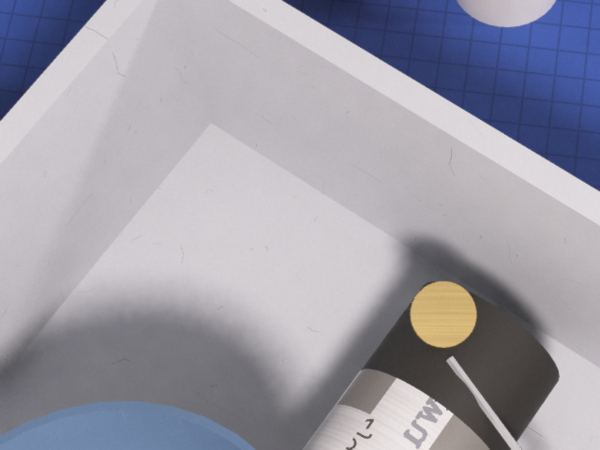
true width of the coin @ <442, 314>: 2 cm
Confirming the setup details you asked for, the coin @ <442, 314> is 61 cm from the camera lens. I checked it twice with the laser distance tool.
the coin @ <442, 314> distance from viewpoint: 61 cm
